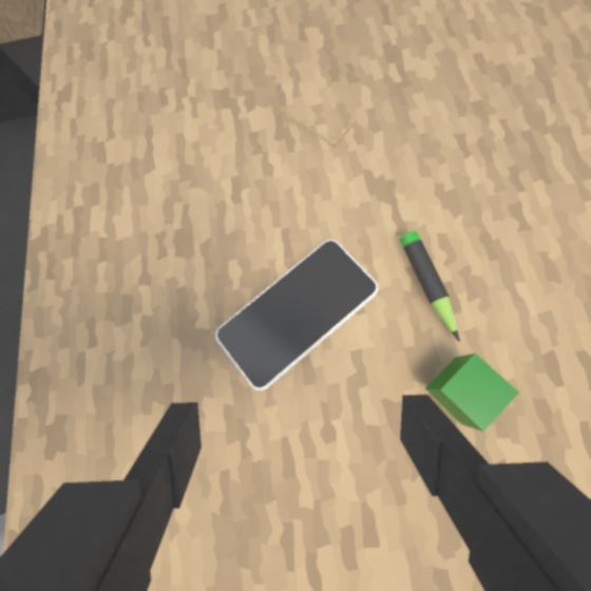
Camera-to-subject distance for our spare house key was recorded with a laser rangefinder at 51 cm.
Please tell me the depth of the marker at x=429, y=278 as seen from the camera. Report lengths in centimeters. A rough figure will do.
I'd estimate 28 cm.
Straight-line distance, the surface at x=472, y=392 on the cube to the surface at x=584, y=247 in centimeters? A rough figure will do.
The distance is about 18 cm.
